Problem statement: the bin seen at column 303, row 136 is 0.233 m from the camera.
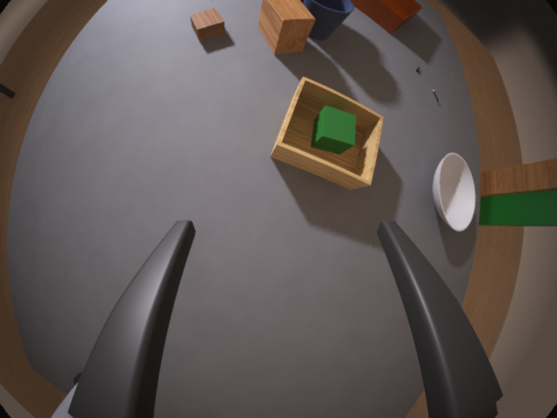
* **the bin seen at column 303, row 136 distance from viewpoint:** 0.233 m
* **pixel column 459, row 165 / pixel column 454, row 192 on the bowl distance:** 0.047 m
